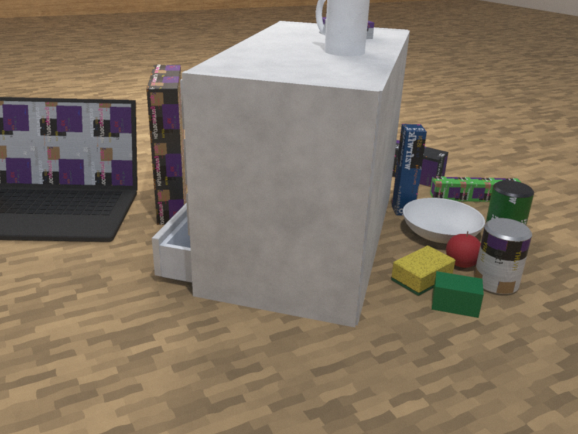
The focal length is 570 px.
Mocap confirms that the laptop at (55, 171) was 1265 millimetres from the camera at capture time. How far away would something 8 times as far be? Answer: 10120 millimetres
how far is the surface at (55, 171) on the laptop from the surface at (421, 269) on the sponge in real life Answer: 825 millimetres
